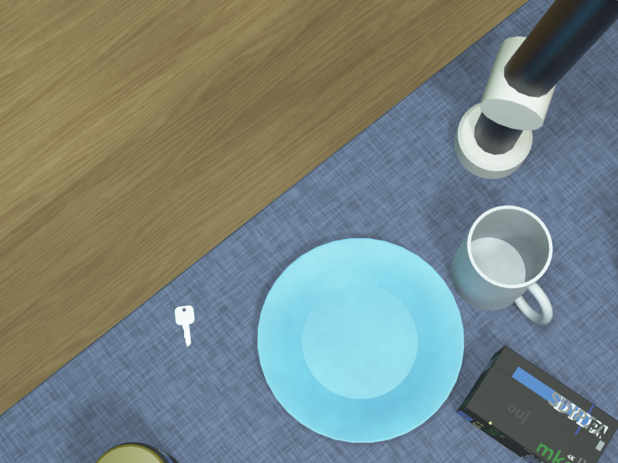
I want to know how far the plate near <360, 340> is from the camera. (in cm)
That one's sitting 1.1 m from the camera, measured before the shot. 110 cm
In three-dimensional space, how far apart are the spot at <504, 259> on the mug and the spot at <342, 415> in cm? 23.8 cm
